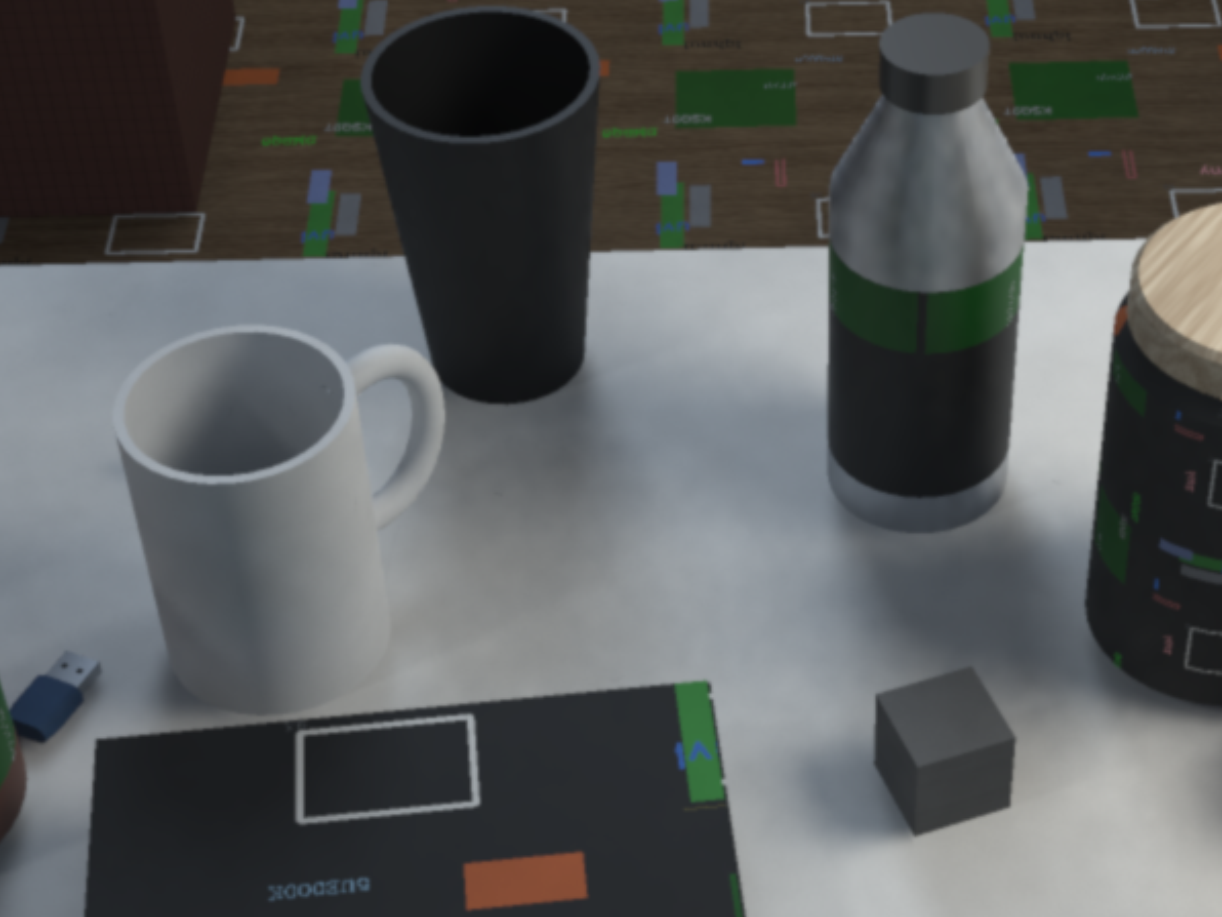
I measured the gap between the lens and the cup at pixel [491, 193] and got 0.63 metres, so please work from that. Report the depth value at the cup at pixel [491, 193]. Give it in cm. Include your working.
Distance from the camera = 63.0 cm, as given
So the depth is 63.0 cm.
